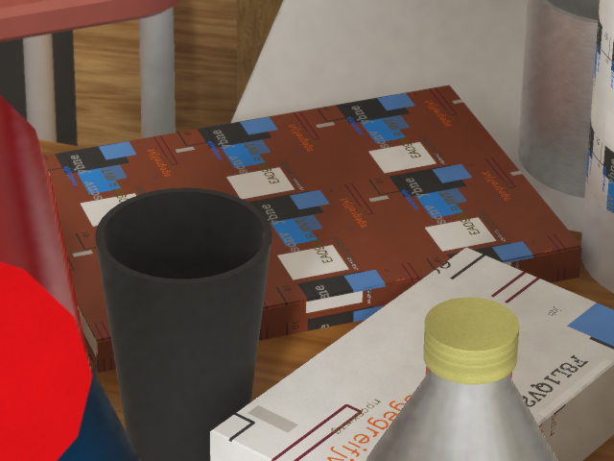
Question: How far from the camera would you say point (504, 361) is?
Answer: about 87.1 centimetres

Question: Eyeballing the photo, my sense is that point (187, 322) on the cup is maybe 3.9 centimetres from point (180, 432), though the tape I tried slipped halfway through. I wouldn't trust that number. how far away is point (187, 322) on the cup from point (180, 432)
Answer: about 5.9 centimetres

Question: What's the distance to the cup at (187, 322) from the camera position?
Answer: about 108.4 centimetres

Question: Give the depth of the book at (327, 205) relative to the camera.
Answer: about 128.1 centimetres

